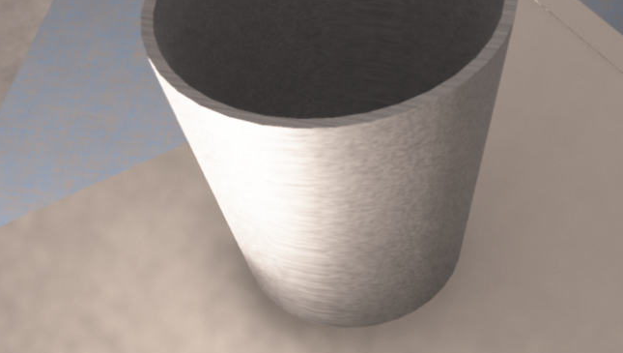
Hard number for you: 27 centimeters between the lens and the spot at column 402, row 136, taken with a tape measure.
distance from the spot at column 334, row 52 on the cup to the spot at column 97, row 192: 9.8 centimeters
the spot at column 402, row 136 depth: 27 centimeters
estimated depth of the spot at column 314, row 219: 29.4 centimeters
